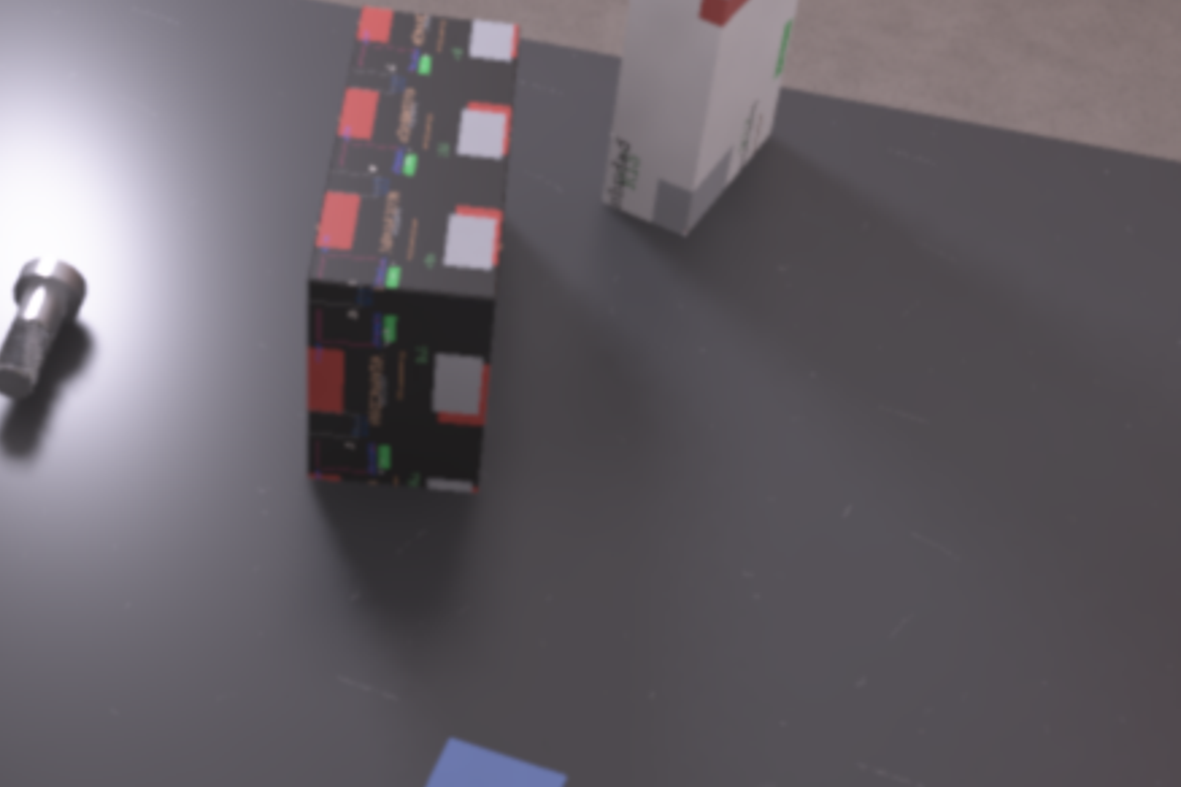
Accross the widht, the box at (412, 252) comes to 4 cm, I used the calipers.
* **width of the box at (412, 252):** 4 cm.
